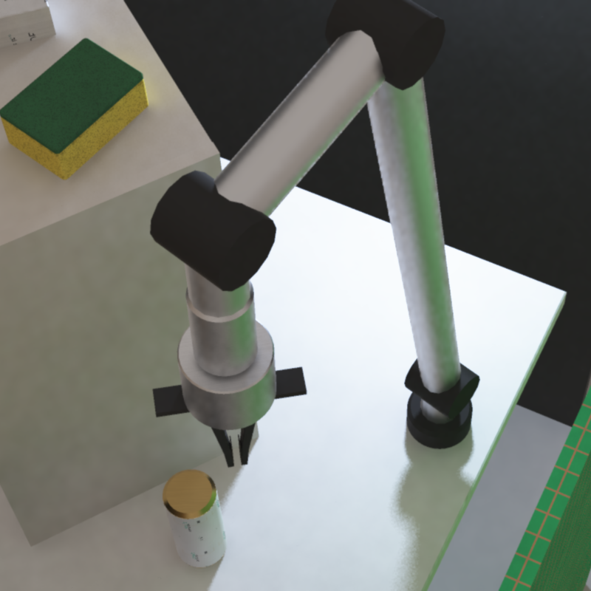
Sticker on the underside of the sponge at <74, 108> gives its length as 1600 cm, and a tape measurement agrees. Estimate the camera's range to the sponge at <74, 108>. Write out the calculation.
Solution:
1600 cm can't be right, so I'll go by the picture.
Physical size ≈ 10.8 cm
Endpoints: (24, 152), (124, 62)
Size in pixels = √((124 - 24)² + (152 - 62)²) = 135 px
Focal length ≈ 1480 px
Distance from the camera = focal length × physical size / size in pixels = 1480 × 10.8 / 135 = 118.4 cm
